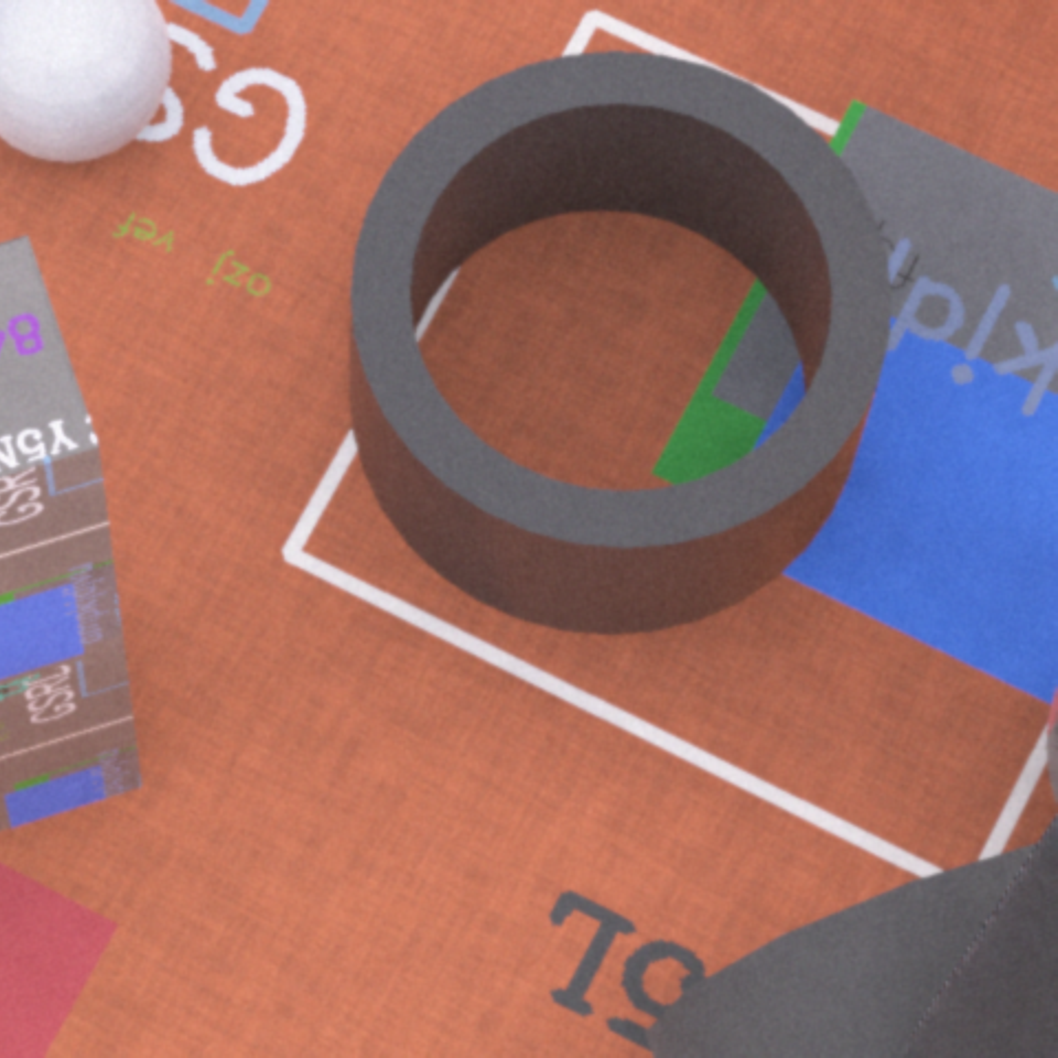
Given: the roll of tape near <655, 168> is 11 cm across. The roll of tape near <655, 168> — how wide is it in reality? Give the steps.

Physical size ~ 11.0 cm (given)
Answer: 11.0 cm
